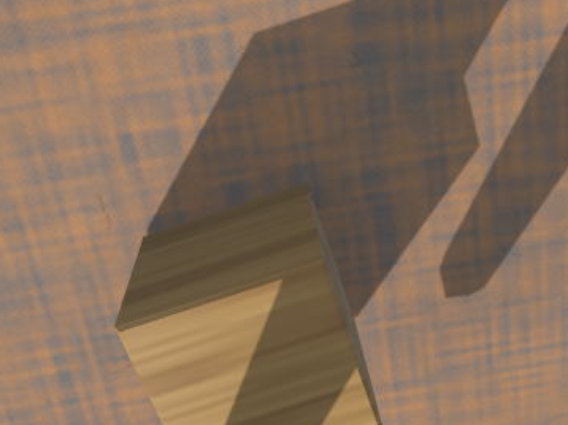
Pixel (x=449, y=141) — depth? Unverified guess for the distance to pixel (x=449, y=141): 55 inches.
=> around 5 inches
